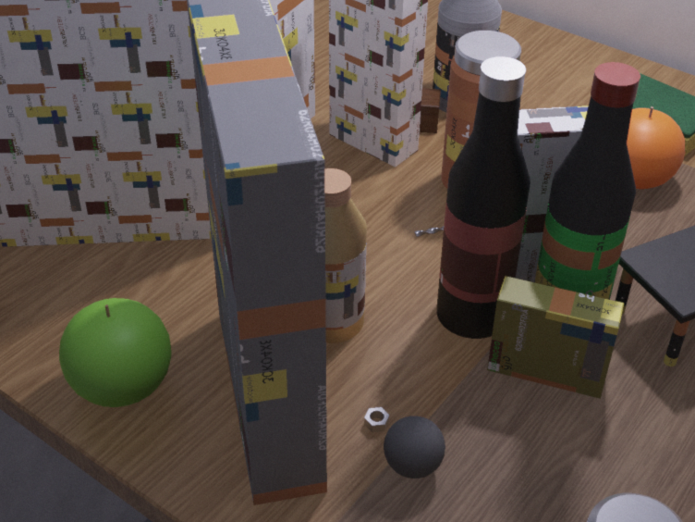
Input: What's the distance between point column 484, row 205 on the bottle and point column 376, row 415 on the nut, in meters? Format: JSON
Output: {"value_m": 0.173}
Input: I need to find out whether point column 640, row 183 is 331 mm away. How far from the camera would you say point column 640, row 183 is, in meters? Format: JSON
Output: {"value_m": 0.941}
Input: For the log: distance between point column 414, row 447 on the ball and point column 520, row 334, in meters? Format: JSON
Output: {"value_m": 0.129}
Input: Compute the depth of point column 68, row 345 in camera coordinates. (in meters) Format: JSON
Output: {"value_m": 0.728}
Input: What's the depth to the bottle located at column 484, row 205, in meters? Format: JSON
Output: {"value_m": 0.734}
